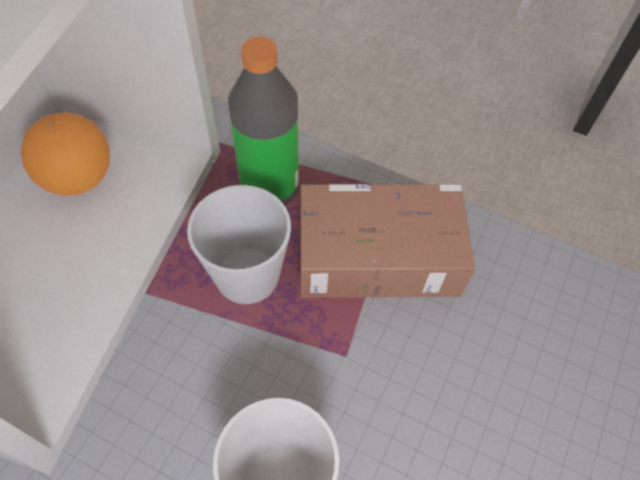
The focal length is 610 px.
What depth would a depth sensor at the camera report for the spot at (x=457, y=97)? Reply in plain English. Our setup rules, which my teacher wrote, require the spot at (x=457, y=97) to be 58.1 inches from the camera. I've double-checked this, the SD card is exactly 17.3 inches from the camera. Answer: In camera coordinates, the spot at (x=457, y=97) has a depth of 72.6 inches.
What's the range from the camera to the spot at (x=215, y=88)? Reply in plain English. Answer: Along the camera's viewing axis, the spot at (x=215, y=88) is 72.4 inches out.
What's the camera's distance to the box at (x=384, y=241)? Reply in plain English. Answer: Measured from the camera, the box at (x=384, y=241) is 22.4 inches away.
